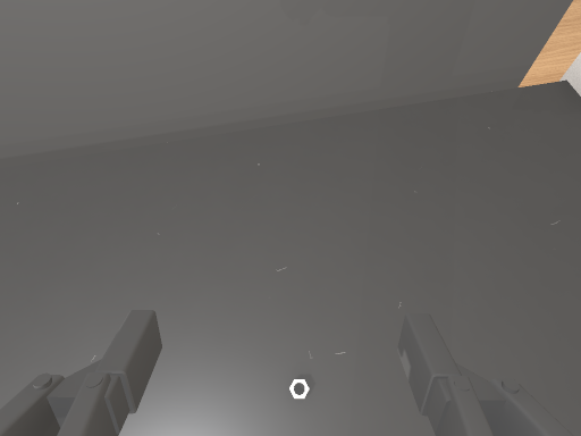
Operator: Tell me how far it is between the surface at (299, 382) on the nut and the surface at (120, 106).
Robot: 56 cm
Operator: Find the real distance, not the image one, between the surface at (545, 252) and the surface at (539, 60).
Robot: 162.8 cm
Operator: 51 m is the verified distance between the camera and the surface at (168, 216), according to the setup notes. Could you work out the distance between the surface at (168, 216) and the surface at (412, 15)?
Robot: 50.9 cm
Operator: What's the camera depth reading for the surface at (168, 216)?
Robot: About 51 cm, going by the photo. Is 51 m a typo?
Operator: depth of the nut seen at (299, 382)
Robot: 38.3 cm
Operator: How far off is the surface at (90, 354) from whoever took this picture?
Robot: 41.9 cm
